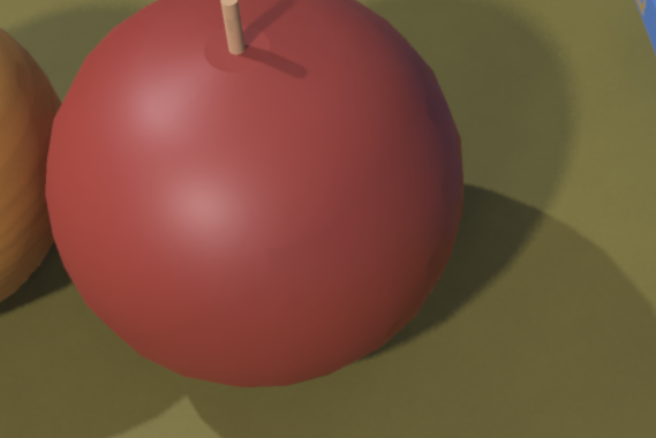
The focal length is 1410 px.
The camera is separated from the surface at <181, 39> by 0.22 metres.
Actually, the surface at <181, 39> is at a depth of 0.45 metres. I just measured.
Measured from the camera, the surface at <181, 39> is 0.45 metres away.
